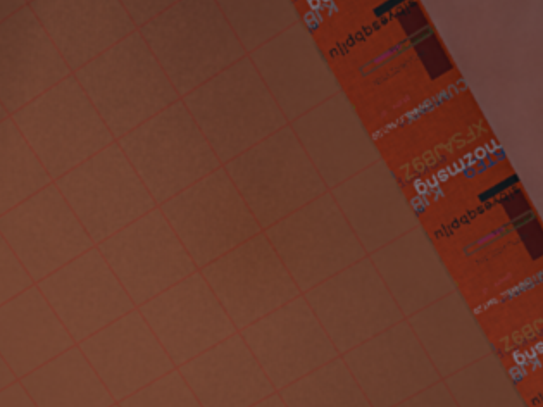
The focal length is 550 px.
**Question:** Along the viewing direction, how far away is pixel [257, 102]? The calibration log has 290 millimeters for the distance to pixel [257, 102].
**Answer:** 290 millimeters

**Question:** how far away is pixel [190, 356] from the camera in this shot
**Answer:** 301 millimeters

